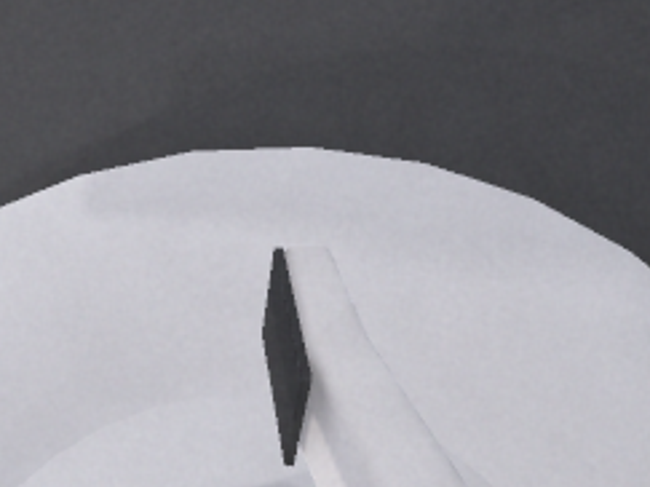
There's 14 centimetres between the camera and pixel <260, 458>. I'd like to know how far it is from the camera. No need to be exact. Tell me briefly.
Depth: 14 centimetres.
